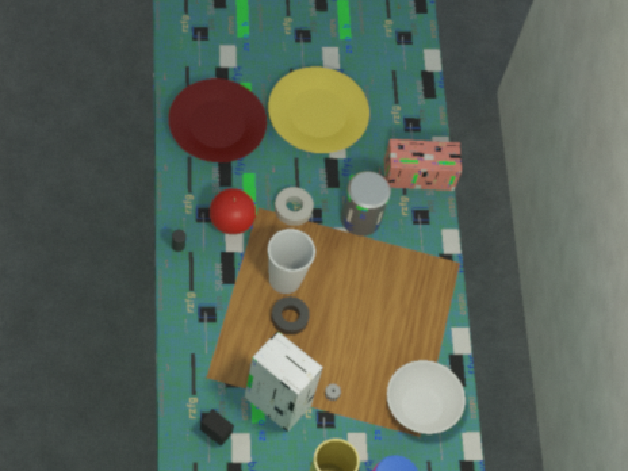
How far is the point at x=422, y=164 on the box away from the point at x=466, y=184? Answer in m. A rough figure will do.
0.8 meters
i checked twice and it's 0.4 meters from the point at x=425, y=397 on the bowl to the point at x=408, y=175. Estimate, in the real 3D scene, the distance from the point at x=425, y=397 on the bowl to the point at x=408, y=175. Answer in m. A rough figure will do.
0.4 meters
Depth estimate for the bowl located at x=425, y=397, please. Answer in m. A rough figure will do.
2.6 meters
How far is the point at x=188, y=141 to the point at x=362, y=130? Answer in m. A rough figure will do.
0.3 meters
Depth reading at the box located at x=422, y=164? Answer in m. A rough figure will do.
2.8 meters
